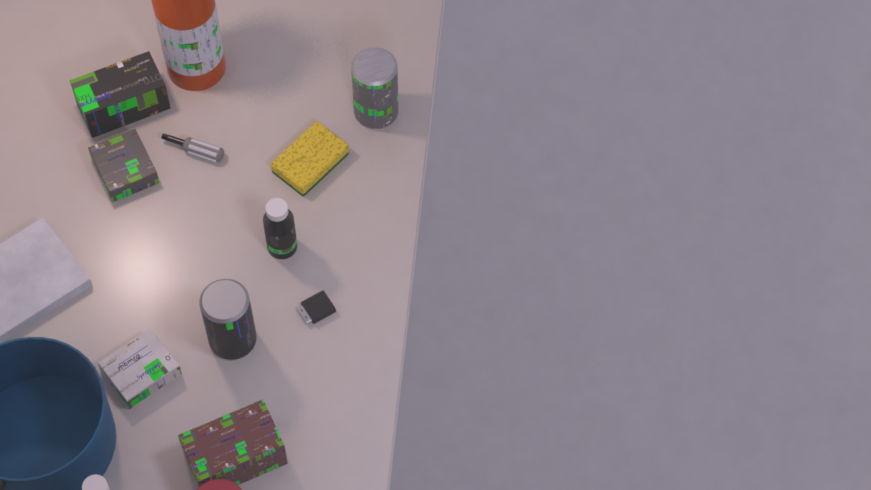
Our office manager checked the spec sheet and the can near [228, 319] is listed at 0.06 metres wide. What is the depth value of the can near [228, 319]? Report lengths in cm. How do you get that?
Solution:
True size ≈ 6.0 cm (as stated)
Edge pixels: (204, 324), (252, 314)
Size in the image = √((252 − 204)² + (324 − 314)²) = 49 px
Focal length ≈ 1770 px
Distance = focal length × true size / size in the image = 1770 × 6.0 / 49 = 216.7 cm
